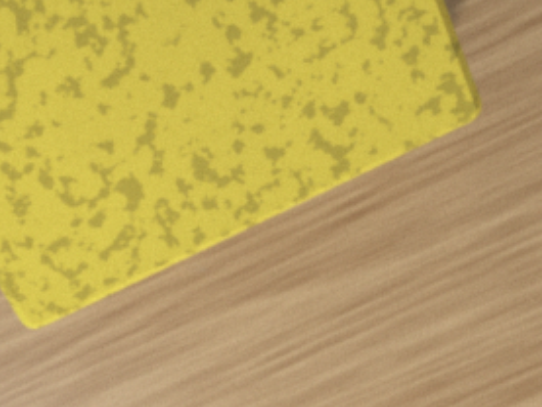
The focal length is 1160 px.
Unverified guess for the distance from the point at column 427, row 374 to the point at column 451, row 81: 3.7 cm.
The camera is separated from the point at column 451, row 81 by 25.7 cm.
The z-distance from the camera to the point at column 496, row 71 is 29.7 cm.
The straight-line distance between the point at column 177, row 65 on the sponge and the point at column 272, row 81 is 2.1 cm.
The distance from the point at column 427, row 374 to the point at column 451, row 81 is 10.1 cm.
